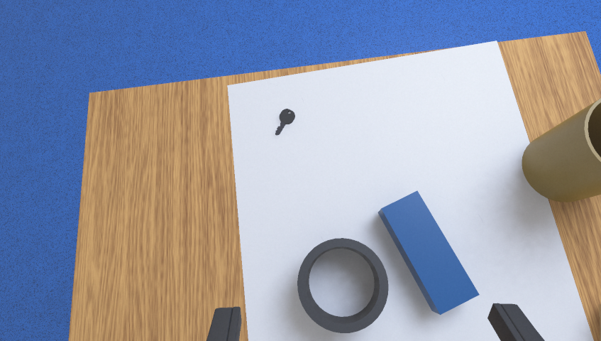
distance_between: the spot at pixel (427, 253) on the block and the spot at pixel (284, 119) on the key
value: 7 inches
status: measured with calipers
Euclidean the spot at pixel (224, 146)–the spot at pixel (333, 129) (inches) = 4
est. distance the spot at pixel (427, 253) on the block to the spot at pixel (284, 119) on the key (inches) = 7
